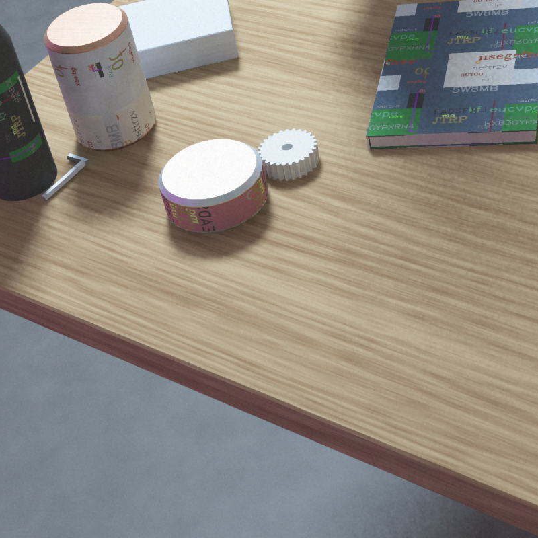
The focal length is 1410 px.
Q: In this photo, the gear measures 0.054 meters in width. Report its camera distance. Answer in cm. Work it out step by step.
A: Real span ≈ 5.4 cm (given)
Opposite edges: (262, 160), (317, 148)
Apparent span = √((317 − 262)² + (160 − 148)²) = 56 px
Depth = focal length × real span ÷ apparent span = 1410 × 5.4 ÷ 56 = 136.0 cm
